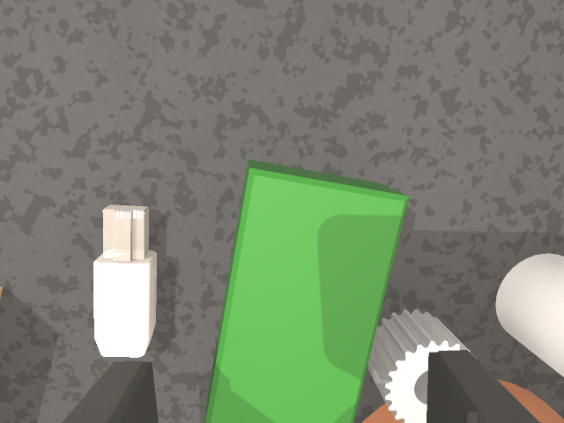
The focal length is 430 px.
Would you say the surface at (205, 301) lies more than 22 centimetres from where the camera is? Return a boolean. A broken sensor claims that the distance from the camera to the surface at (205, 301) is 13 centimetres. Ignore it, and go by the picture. False.
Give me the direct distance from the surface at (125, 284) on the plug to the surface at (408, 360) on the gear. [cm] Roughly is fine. 9
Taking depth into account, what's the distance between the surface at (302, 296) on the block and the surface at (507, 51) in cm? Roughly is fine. 10
